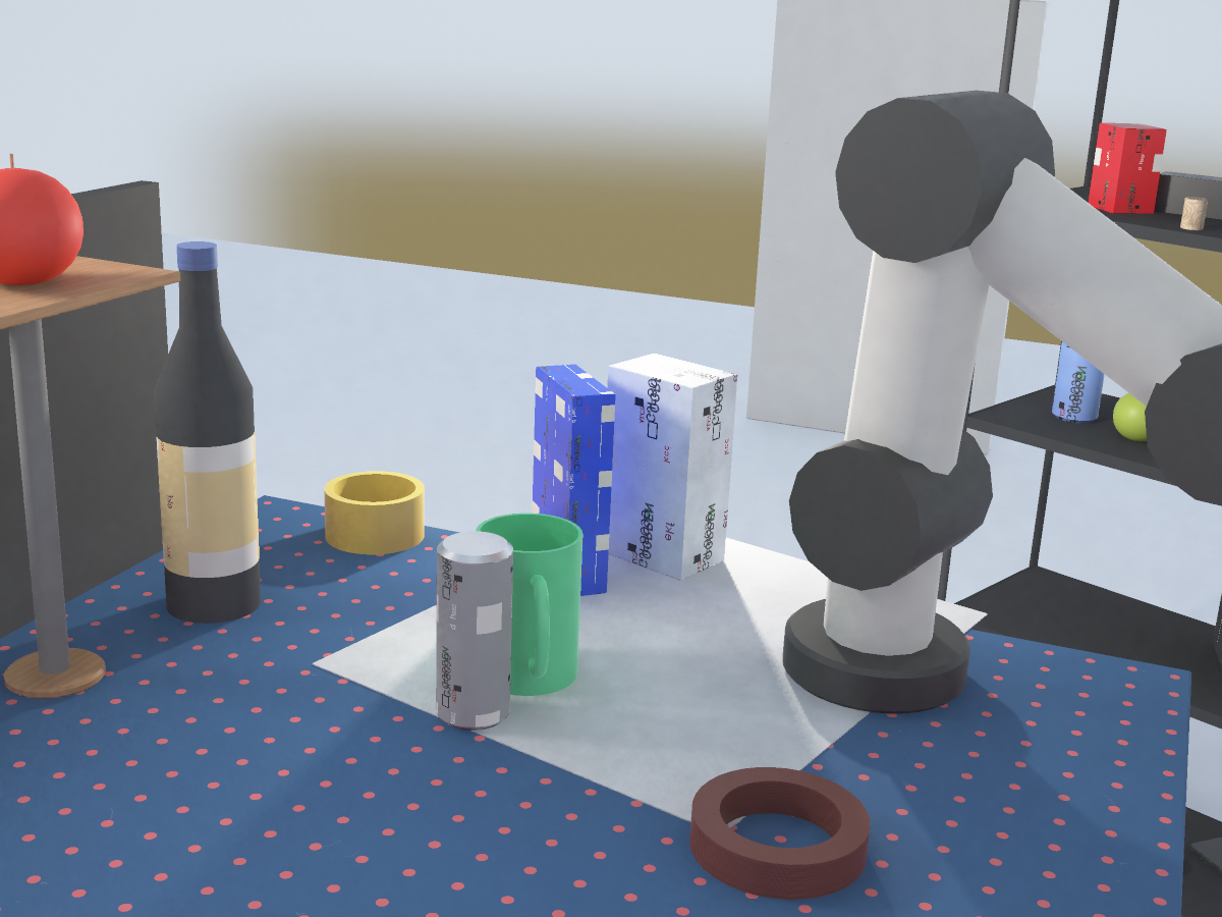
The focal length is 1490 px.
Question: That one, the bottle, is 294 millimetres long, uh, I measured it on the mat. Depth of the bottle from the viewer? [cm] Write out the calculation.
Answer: True size = 29.4 cm (given)
Edges: (197, 241), (212, 623)
Apparent size = √((212 − 197)² + (623 − 241)²) = 382 px
Depth = focal length × true size ÷ apparent size = 1490 × 29.4 ÷ 382 = 114.7 cm
